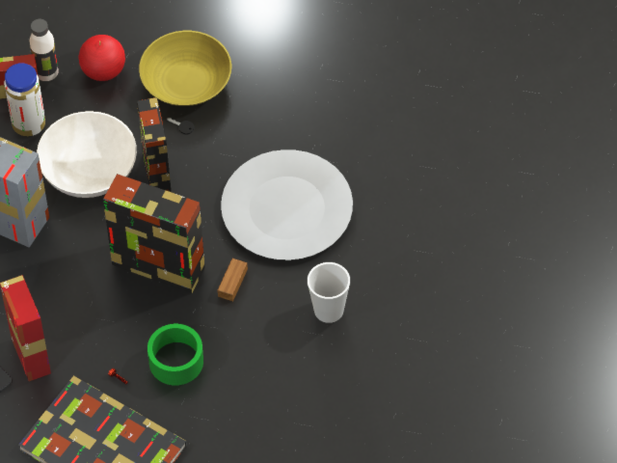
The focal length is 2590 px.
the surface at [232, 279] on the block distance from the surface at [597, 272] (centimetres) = 63
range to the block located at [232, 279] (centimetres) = 447
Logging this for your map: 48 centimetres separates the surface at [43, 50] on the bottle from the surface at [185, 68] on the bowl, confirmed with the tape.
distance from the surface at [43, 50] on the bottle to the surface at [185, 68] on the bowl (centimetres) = 48
